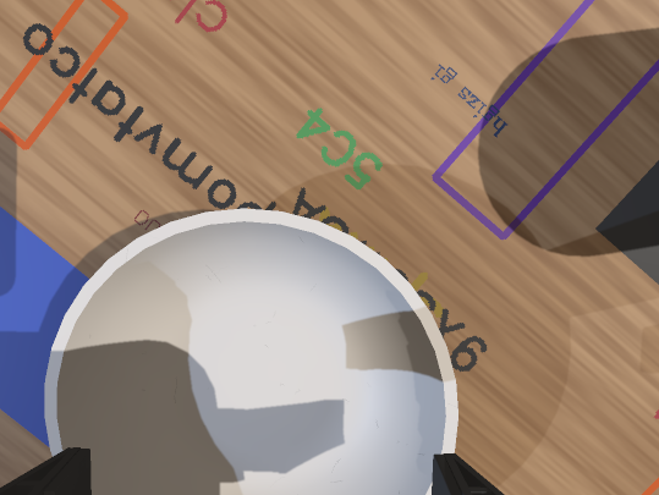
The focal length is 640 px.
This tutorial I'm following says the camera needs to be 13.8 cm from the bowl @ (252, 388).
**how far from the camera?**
17.6 cm

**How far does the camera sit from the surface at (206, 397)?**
17.6 cm

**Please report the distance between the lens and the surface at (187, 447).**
17.7 cm

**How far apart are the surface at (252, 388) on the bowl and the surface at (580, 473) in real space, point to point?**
9.6 cm

